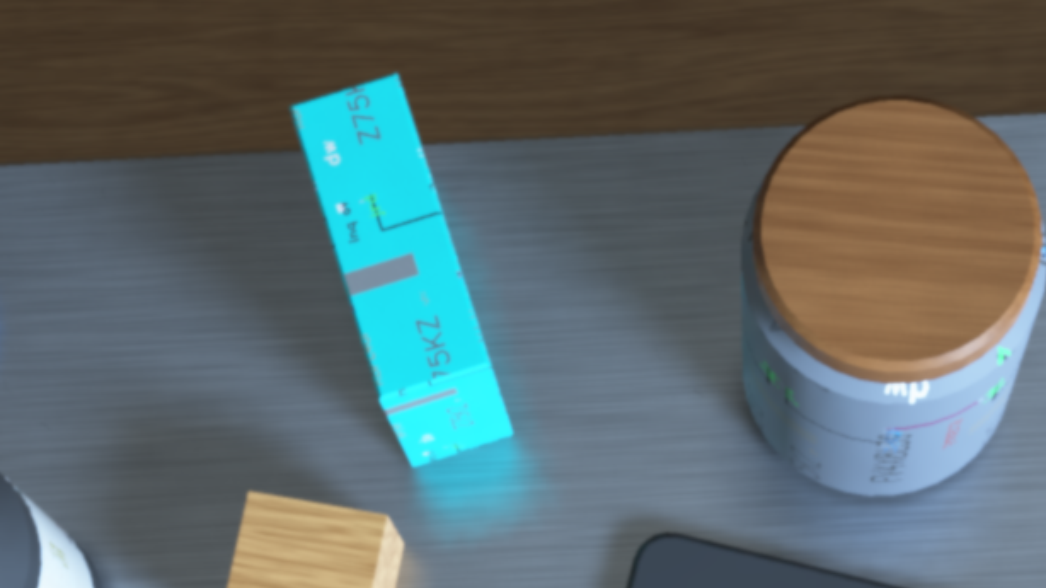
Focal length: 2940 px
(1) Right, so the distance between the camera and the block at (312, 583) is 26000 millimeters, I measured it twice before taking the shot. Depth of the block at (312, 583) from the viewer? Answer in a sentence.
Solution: About 758 millimeters, going by the photo. Is 26000 millimeters a typo?
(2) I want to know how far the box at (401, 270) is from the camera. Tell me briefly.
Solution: 738 millimeters or so.
